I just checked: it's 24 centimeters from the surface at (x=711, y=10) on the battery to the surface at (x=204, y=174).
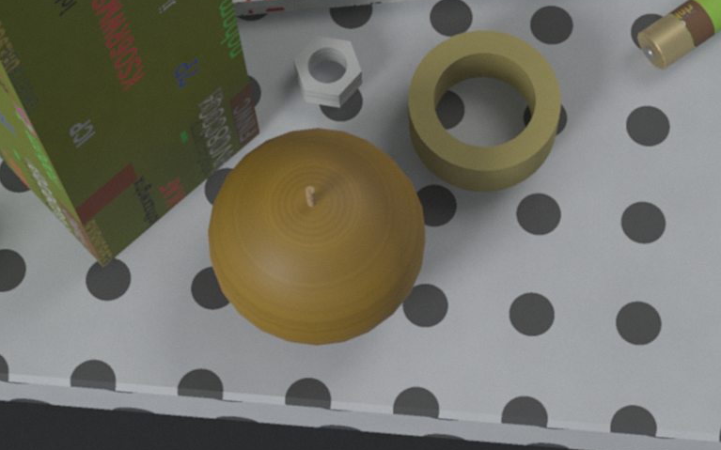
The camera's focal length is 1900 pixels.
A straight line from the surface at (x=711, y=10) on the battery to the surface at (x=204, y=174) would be 24 centimeters long.
